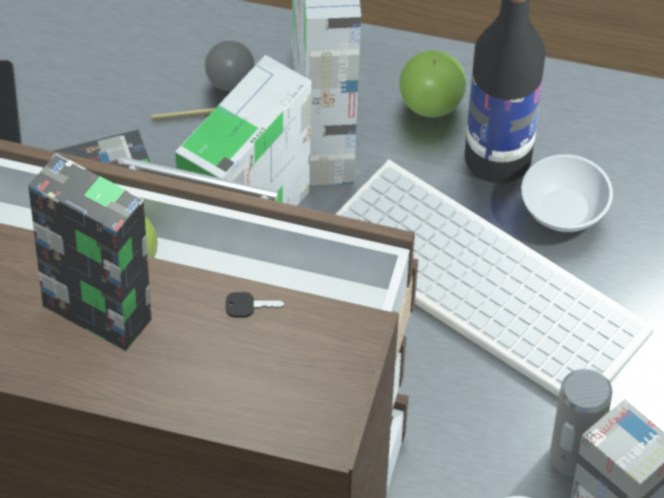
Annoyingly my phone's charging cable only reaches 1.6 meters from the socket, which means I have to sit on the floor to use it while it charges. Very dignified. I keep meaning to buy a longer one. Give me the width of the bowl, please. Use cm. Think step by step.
Depth ≈ 304.3 cm
Edge pixels: (522, 193), (611, 193)
Size in the image = 611 - 522 = 89 px
Focal length ≈ 2770 px
Physical size = depth · size in the image / focal length = 304.3 · 89 / 2770 = 9.8 cm
